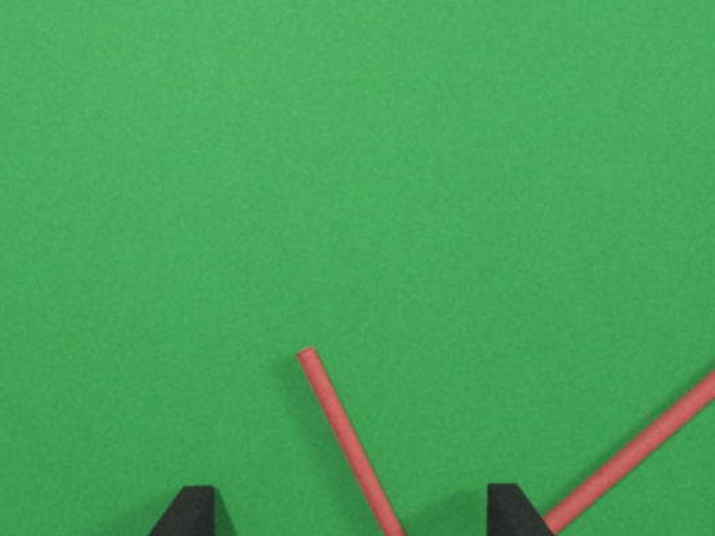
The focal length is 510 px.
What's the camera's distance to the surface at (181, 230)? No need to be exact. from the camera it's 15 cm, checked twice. 15 cm
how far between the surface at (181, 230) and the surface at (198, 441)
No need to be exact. 6 cm
